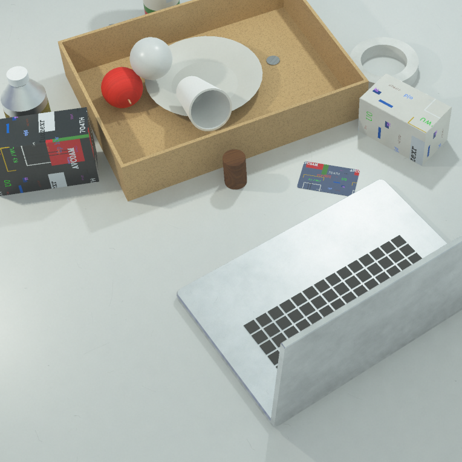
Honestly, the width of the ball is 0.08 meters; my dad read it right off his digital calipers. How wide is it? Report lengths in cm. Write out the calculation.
Physical size = 8.0 cm (your figure)
So the width is 8.0 cm.
